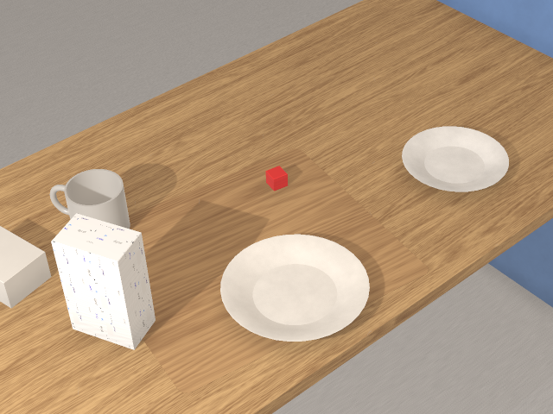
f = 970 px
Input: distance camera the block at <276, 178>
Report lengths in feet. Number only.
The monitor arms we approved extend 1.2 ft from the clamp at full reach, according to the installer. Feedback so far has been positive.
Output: 5.2
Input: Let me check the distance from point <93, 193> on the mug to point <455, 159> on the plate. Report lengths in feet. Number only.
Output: 2
